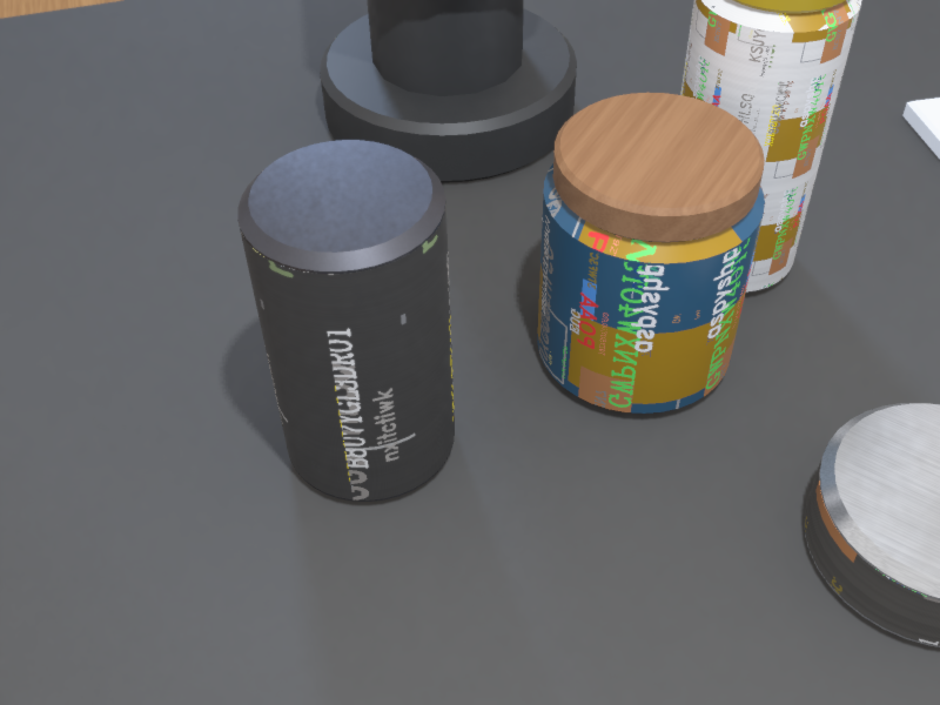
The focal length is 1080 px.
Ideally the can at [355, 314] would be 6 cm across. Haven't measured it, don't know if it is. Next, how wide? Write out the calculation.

Distance from the camera ≈ 36.0 cm
Edge pixels: (263, 340), (449, 300)
Size in pixels = sqrt((449 - 263)^2 + (340 - 300)^2) = 190 px
Physical size = distance from the camera * size in pixels / focal length = 36.0 * 190 / 1080 = 6.3 cm
